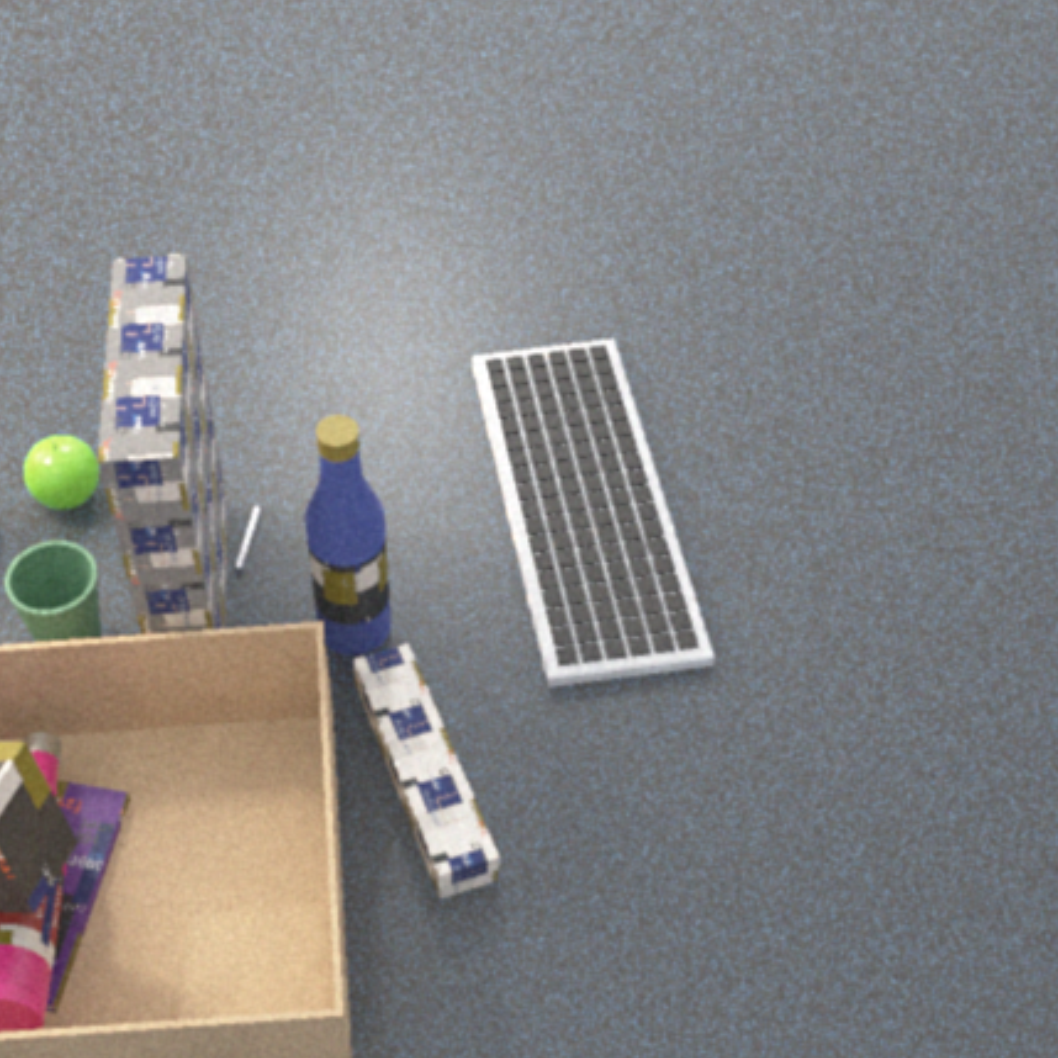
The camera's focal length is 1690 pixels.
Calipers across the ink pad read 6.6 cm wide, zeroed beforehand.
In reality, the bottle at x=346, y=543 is 6 cm wide.
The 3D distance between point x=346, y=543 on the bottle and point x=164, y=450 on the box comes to 19 cm.
